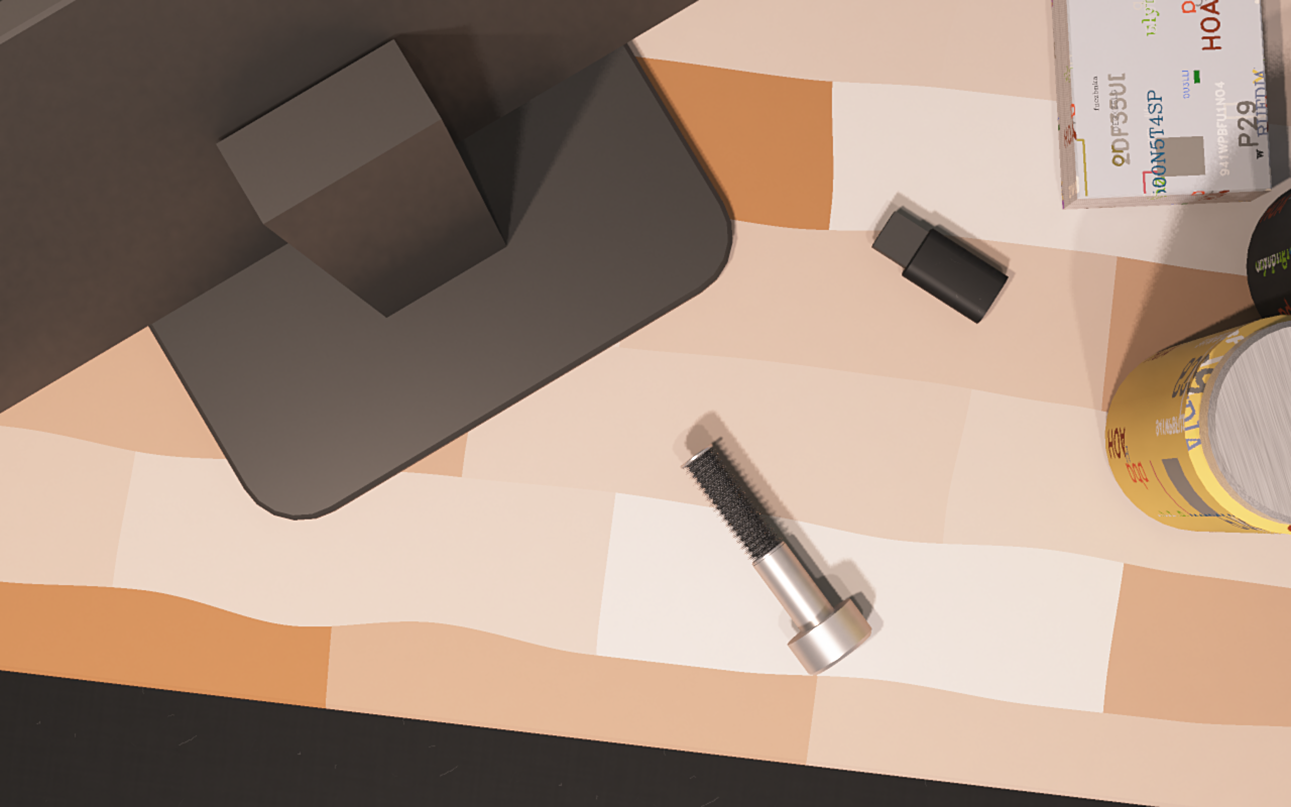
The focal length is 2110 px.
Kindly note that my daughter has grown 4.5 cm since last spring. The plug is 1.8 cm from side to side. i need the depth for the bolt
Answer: 66.1 cm.
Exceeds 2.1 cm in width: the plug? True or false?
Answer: False.
